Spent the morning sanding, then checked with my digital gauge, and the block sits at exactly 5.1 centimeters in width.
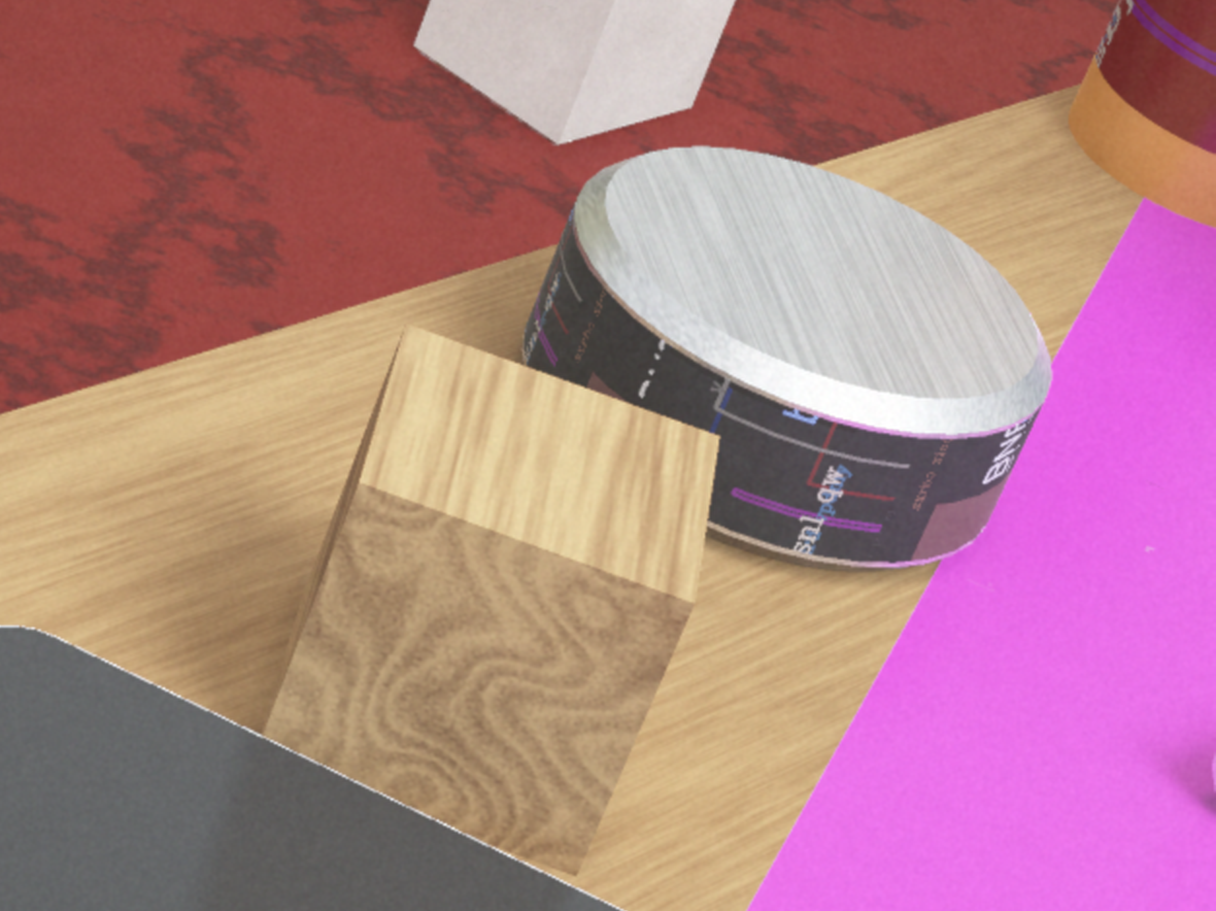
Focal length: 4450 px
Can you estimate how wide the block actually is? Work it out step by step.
Actual size: about 5.1 cm (given)
Answer: 5.1 cm
